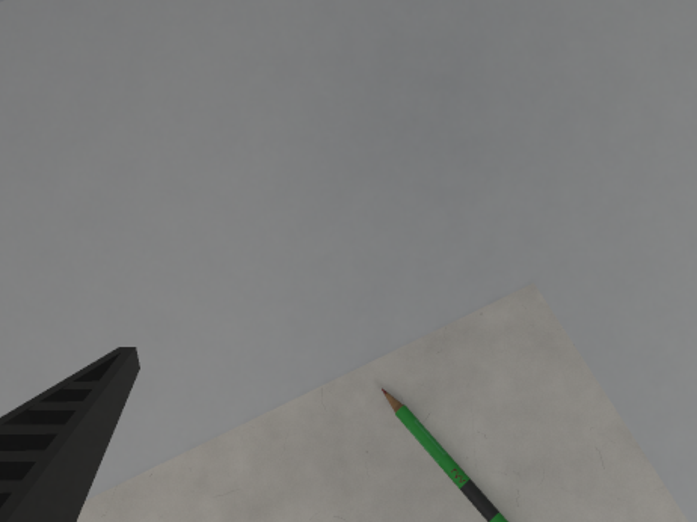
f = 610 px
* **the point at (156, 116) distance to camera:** 56.8cm
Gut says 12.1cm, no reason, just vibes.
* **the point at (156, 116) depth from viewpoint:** 56.8cm
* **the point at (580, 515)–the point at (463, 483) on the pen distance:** 6.8cm
